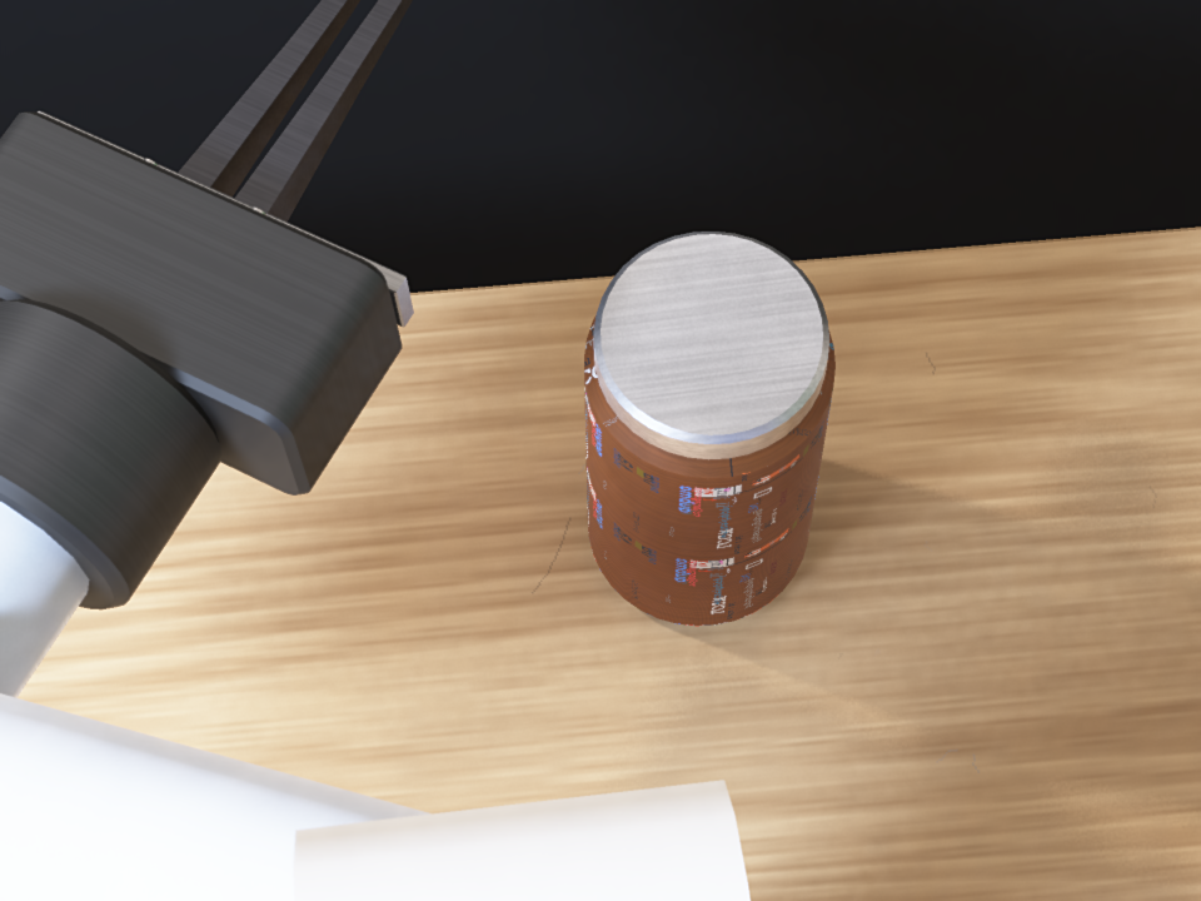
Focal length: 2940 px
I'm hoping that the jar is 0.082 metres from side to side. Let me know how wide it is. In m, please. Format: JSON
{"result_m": 0.072}
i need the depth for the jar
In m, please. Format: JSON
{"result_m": 0.842}
